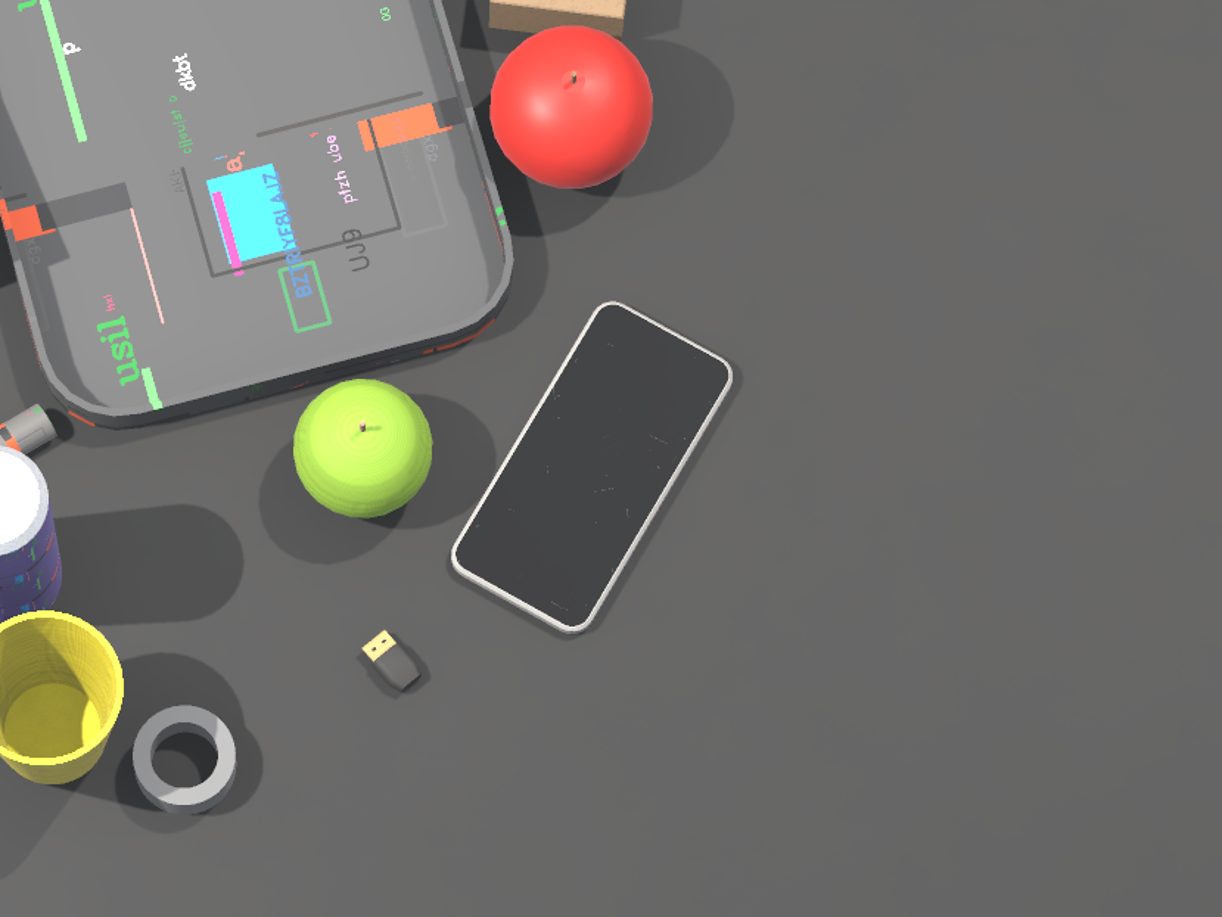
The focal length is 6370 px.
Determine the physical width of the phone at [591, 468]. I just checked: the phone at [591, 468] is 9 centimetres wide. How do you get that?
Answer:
True size ~ 9.0 cm (your figure)
Answer: 9.0 cm
